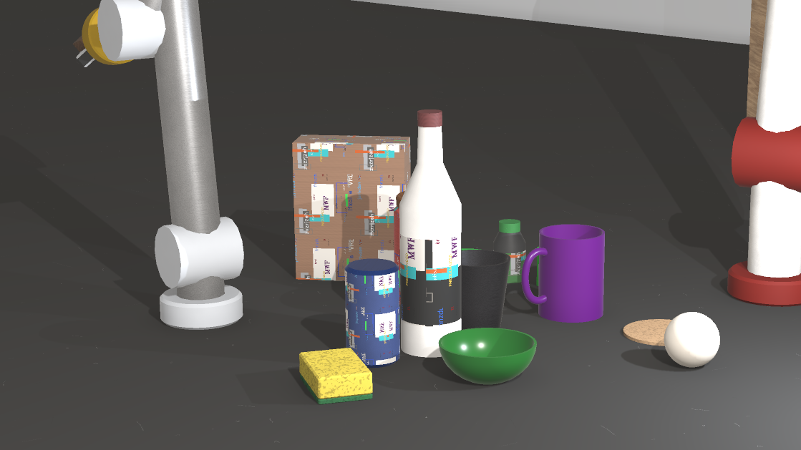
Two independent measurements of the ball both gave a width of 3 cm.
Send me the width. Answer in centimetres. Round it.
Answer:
3 cm wide.
